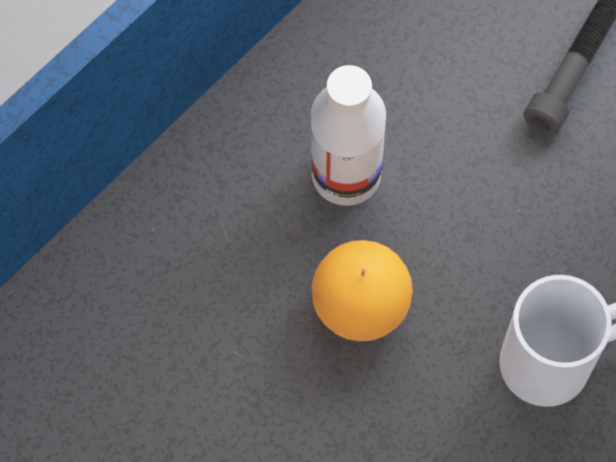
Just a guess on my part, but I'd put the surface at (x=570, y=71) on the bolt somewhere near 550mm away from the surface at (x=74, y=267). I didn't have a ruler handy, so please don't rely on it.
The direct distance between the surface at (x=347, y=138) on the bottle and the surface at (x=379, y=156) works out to 59mm.
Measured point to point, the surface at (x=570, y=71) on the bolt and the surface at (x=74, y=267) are 404mm apart.
